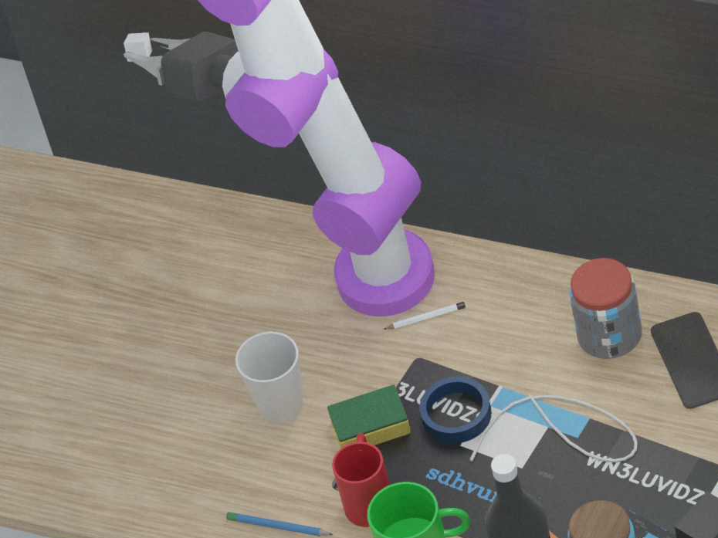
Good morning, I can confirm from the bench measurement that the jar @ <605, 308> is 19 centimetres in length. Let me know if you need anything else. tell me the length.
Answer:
19 centimetres
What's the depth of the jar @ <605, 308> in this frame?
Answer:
660 centimetres
